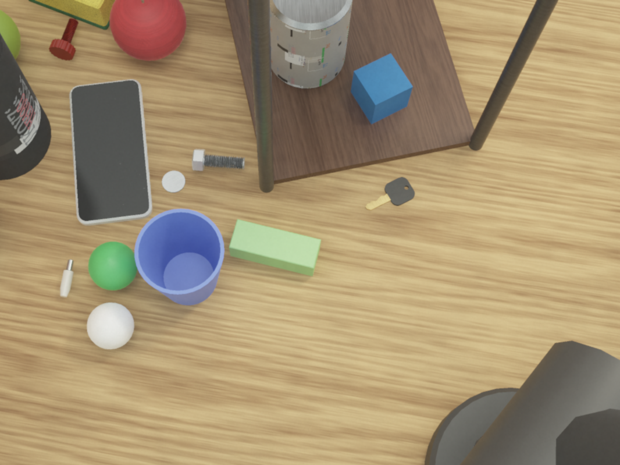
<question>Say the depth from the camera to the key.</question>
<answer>31.7in.</answer>
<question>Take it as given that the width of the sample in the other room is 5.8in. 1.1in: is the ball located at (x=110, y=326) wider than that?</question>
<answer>Yes.</answer>
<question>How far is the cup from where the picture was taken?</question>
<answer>30.9in.</answer>
